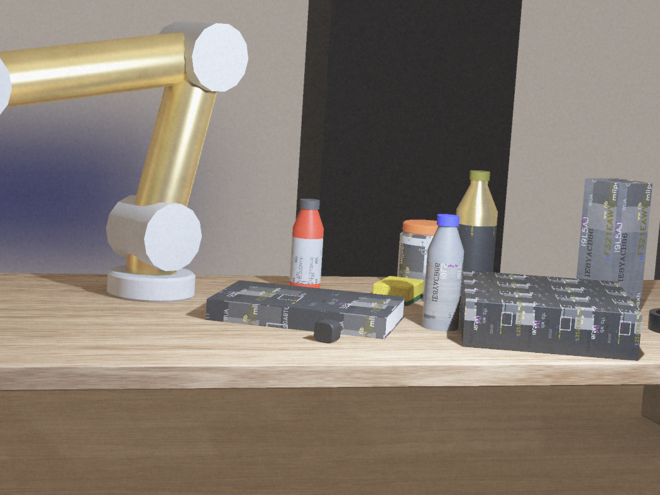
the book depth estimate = 1.91m
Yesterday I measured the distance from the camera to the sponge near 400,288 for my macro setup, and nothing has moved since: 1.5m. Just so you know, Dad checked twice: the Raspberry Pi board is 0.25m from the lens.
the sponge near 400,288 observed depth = 1.5m
